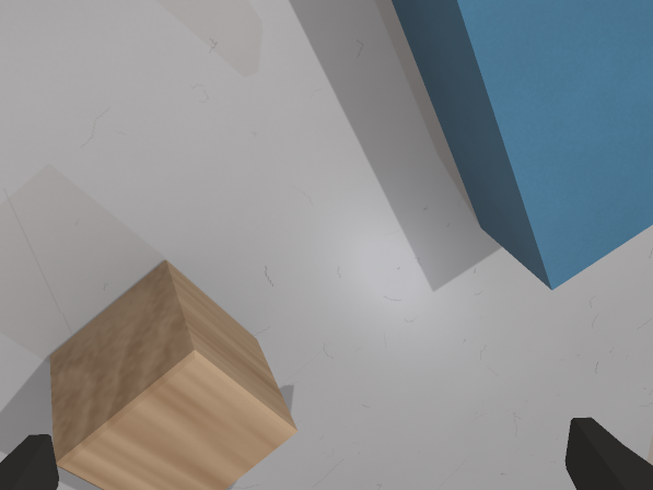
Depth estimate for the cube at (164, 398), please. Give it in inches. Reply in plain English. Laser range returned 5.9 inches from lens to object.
The answer is 5.9 inches.
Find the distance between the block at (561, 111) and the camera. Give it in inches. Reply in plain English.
It's 6.1 inches away.
